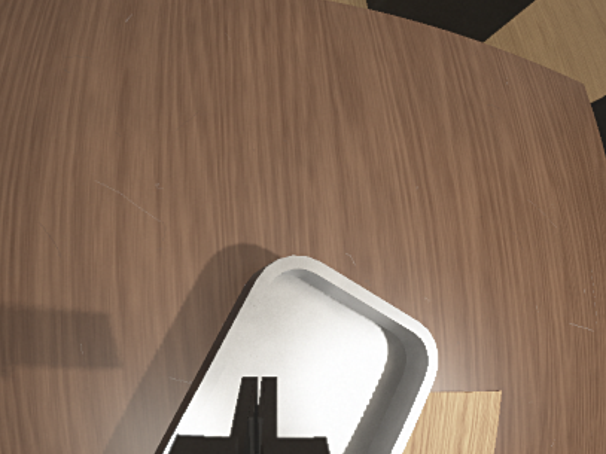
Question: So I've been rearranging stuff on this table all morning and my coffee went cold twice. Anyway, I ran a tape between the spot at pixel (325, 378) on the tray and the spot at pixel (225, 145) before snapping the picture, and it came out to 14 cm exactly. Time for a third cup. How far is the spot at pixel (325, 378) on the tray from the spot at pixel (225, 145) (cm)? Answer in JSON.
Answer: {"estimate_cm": 14}

